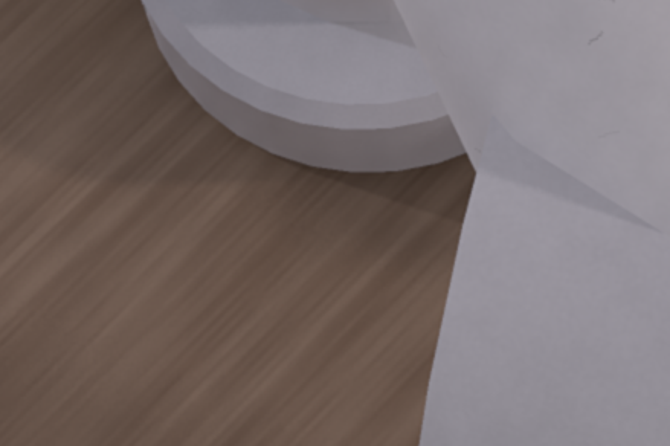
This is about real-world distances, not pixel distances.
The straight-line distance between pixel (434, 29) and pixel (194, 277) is 29.4 cm.
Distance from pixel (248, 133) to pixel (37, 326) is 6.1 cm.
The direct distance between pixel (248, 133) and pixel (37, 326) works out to 6.1 cm.
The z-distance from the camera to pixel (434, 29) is 30.1 cm.
